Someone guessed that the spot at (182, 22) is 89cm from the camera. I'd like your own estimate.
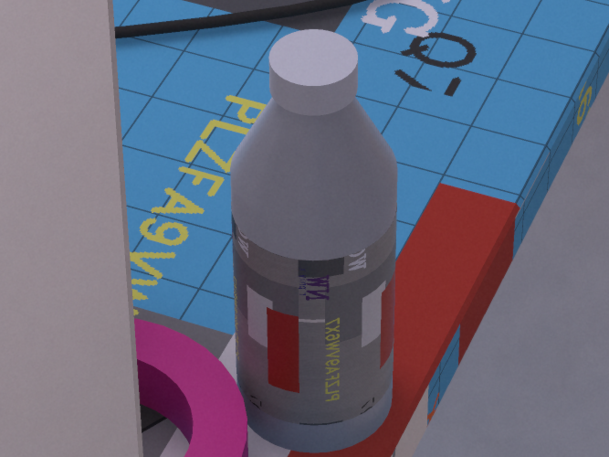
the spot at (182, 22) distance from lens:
118.4cm
